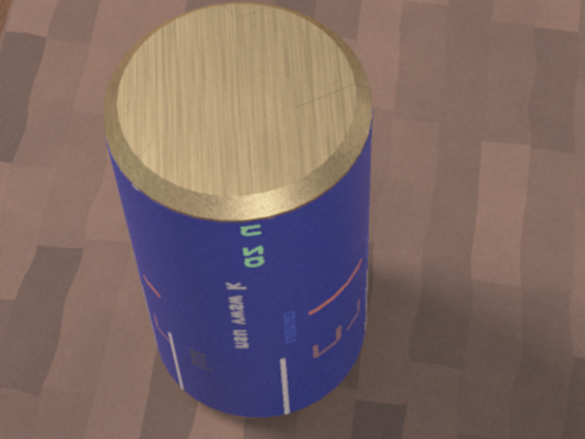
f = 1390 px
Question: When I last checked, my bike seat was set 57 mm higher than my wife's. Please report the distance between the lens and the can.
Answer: 322 mm

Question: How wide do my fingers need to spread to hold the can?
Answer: 64 mm

